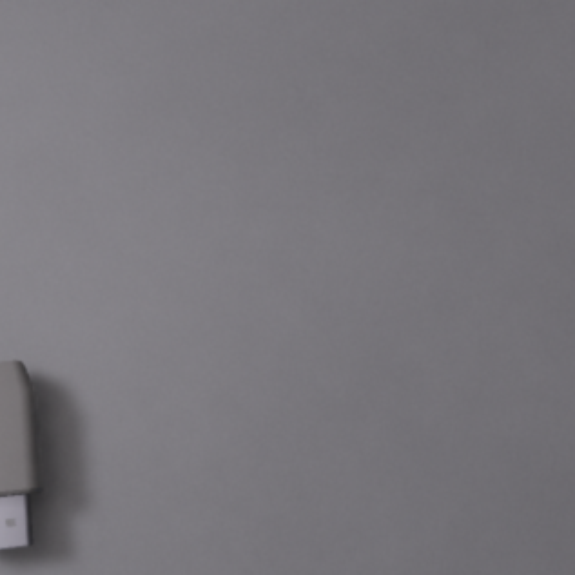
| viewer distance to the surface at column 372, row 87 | 18 cm |
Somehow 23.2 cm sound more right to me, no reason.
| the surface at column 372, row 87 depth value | 18 cm |
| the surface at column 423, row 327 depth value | 16.5 cm |
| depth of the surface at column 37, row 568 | 13.4 cm |
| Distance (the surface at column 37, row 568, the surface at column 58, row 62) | 10.7 cm |
